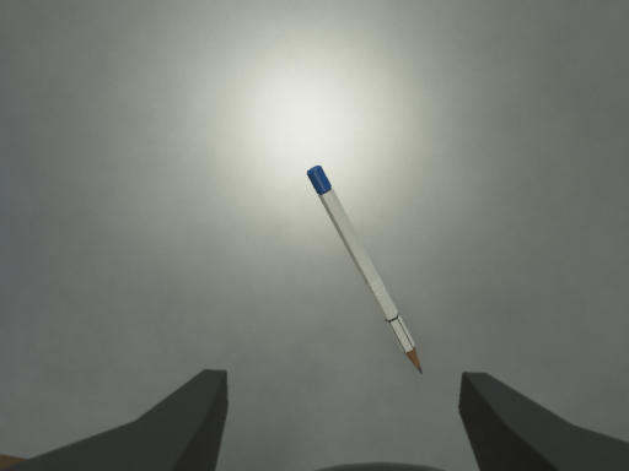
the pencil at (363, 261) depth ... 9.3 inches
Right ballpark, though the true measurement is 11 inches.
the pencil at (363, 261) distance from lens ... 11 inches
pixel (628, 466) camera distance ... 3.9 inches
